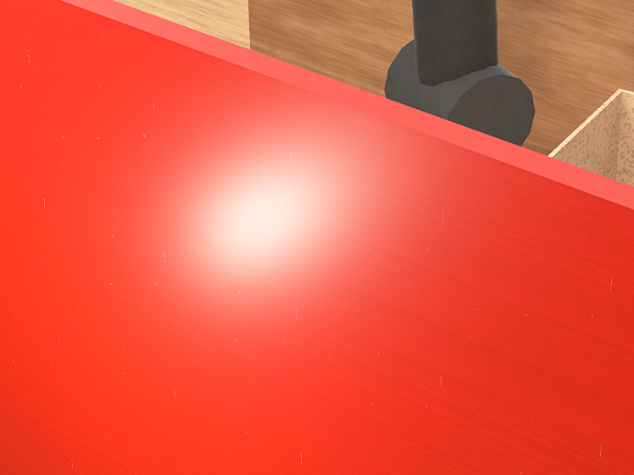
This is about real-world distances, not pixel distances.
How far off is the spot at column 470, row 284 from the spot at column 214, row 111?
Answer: 0.2m
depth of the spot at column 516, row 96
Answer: 1.98m
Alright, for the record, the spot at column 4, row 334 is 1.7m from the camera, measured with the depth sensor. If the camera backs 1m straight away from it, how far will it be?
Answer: 2.7m
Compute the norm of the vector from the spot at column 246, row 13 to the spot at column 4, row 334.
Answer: 3.34m
